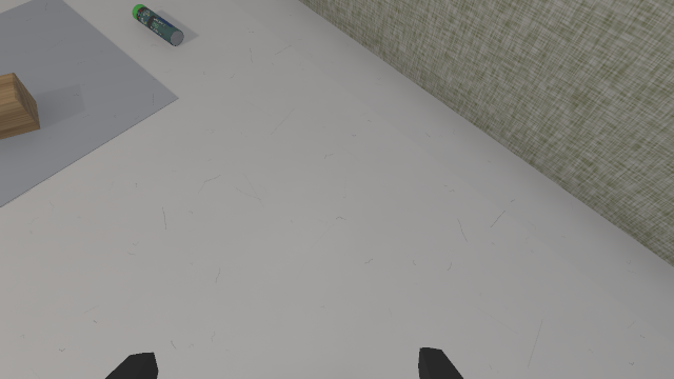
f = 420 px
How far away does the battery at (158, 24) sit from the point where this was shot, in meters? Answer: 0.454 m.
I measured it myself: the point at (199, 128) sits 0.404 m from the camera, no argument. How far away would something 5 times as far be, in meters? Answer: 2.02 m.
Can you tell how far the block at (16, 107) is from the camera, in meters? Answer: 0.362 m.
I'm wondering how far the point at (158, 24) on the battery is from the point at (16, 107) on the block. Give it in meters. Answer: 0.165 m.
